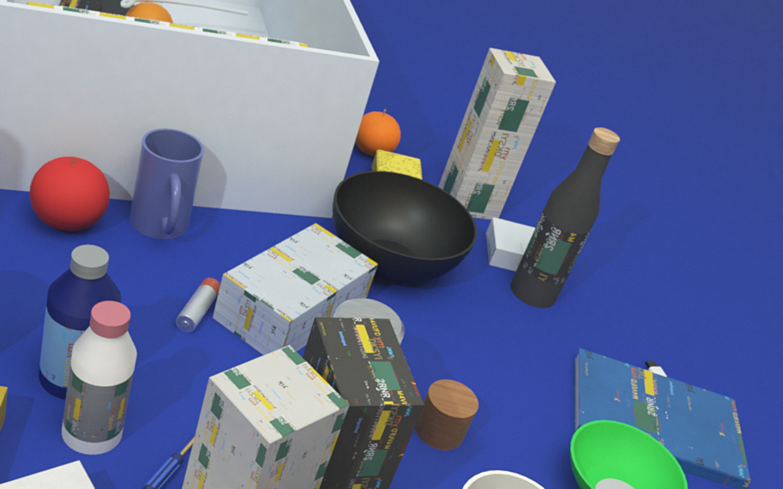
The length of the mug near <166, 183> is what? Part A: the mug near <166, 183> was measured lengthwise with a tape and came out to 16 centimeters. 16 centimeters.
